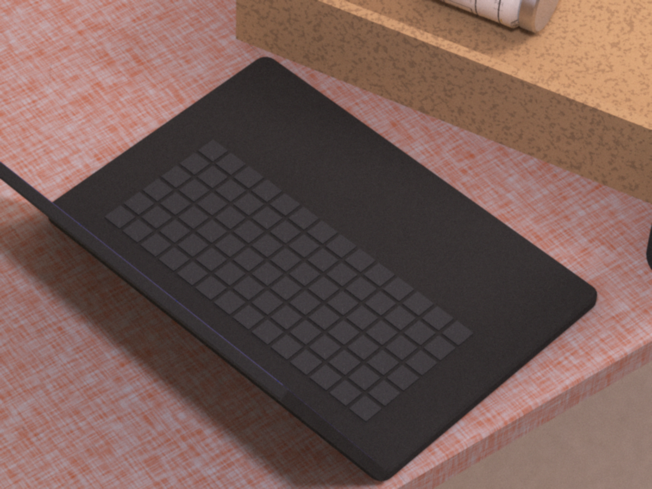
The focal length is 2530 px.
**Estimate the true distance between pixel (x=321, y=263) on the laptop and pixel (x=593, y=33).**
33 centimetres

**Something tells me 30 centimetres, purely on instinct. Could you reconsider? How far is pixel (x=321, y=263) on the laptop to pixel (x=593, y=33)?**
33 centimetres

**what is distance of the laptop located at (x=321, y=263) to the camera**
183 centimetres

